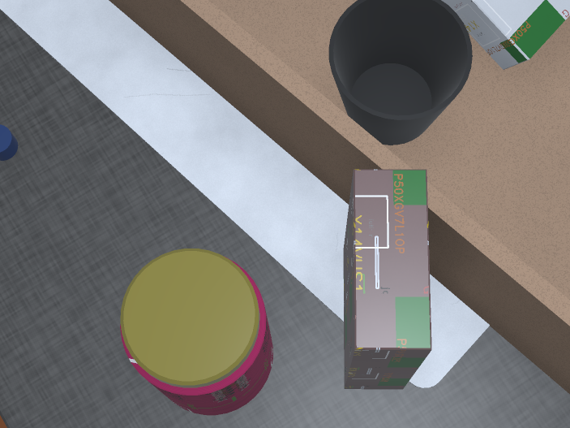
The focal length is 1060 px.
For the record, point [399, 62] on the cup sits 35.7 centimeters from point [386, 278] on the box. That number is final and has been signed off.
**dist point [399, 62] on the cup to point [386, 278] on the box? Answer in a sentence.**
Going straight from point [399, 62] on the cup to point [386, 278] on the box covers 35.7 centimeters.

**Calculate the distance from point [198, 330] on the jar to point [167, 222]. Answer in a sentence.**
Point [198, 330] on the jar and point [167, 222] are 25 centimeters apart.

